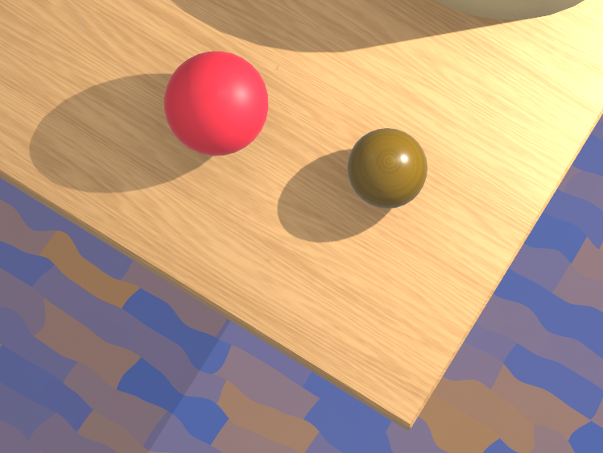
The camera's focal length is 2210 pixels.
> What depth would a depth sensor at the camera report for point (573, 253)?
Seen from the camera, point (573, 253) lies at a depth of 2.23 m.
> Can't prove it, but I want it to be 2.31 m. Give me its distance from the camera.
The depth of point (573, 253) is 2.23 m.
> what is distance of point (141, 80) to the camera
Measured from the camera, point (141, 80) is 1.44 m away.
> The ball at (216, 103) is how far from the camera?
In camera coordinates, the ball at (216, 103) has a depth of 1.37 m.
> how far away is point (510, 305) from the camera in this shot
The distance between the lens and point (510, 305) is 2.22 m.
